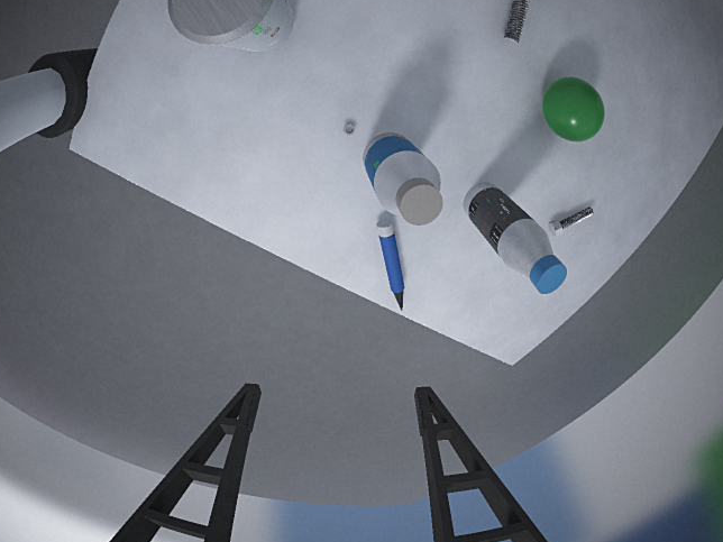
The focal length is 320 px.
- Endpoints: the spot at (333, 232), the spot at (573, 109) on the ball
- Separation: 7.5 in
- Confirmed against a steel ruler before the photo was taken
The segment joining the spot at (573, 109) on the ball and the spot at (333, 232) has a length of 7.5 in.
